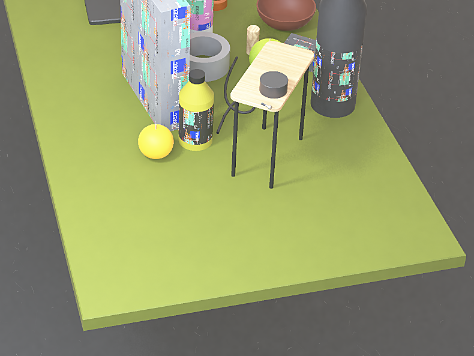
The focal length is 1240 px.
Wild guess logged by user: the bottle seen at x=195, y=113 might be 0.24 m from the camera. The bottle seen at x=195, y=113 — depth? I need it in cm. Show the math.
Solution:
Actual span ≈ 6.3 cm
Edge pixels: (179, 109), (213, 109)
Span in the image = 213 - 179 = 34 px
Distance = focal length · actual span / span in the image = 1240 · 6.3 / 34 = 229.8 cm
